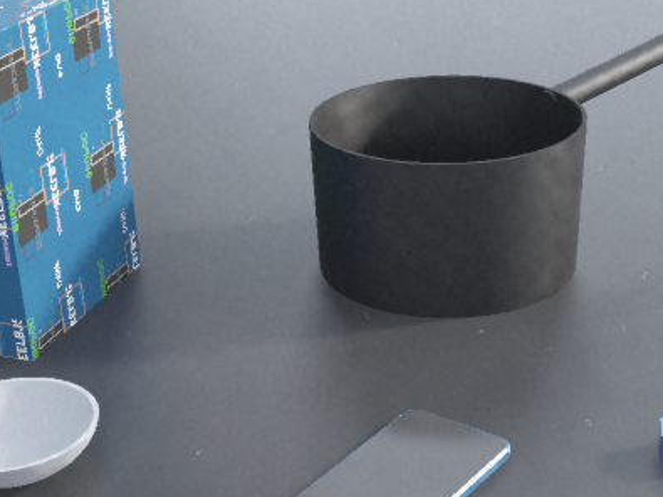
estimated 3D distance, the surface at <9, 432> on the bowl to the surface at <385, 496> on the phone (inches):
9
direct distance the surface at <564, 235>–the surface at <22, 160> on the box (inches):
15
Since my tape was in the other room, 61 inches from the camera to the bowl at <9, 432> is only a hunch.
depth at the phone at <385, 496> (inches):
28
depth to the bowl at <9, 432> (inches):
31
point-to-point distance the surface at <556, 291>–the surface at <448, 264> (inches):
4
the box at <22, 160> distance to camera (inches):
33
